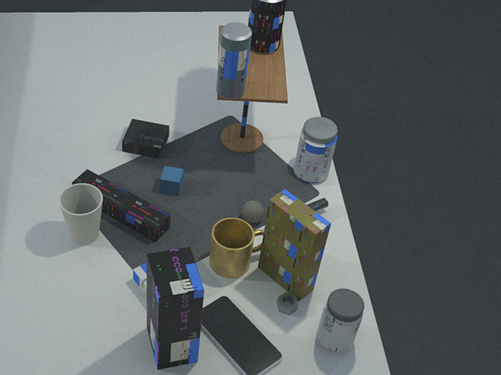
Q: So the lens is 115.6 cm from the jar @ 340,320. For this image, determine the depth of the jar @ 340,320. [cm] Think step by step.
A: Distance from the camera ~ 115.6 cm (your figure)
So the depth is 115.6 cm.
